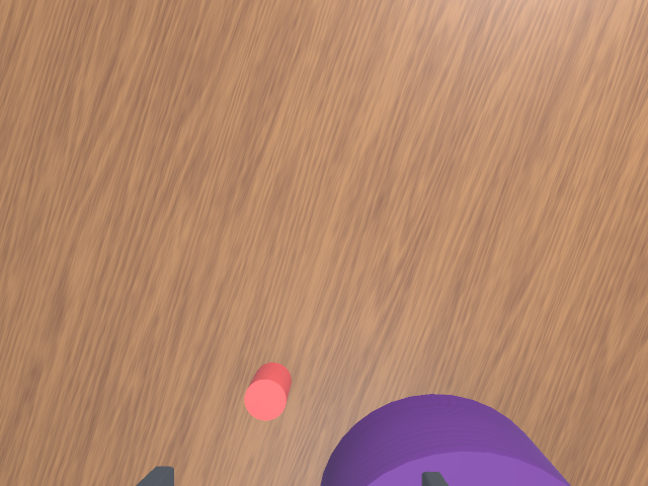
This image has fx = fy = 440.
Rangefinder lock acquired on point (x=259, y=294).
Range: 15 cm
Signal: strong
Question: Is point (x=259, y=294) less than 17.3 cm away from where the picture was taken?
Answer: yes

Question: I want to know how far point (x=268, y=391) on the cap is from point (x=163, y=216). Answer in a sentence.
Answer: It comes to 6.8 cm.

